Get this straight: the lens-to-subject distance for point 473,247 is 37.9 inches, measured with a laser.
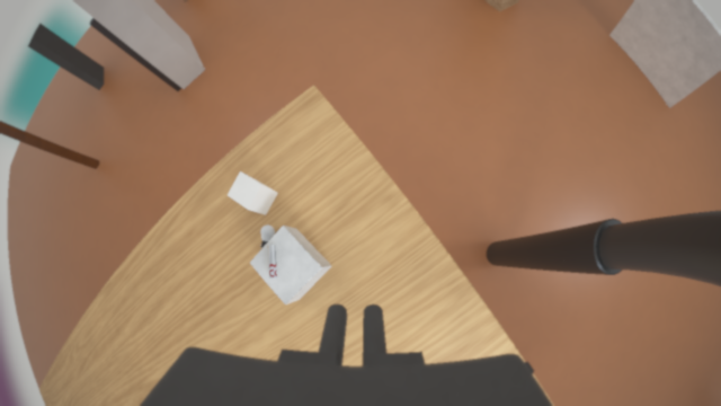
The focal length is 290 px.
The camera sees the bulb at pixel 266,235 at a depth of 16 inches.
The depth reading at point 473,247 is 37.9 inches.
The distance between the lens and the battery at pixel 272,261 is 13.9 inches.
